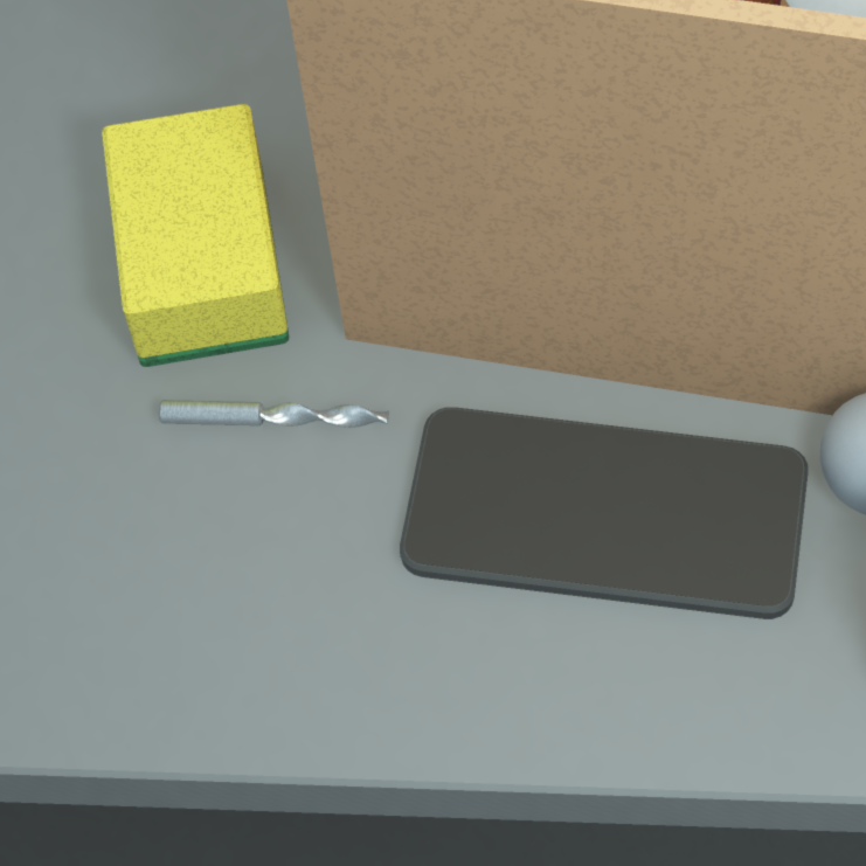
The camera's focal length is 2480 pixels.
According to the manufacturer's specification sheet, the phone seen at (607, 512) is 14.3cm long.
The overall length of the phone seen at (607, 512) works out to 14.3cm.
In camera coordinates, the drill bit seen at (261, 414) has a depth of 92.5cm.
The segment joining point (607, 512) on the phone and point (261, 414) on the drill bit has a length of 13.6cm.
